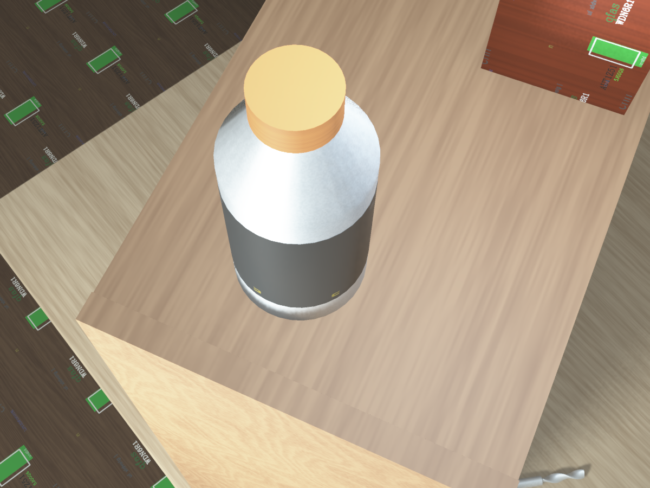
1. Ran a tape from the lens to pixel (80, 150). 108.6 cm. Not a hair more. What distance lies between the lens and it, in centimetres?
The depth is 108.6 cm.
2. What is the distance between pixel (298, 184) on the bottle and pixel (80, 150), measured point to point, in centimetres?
Straight line: 84.7 cm.
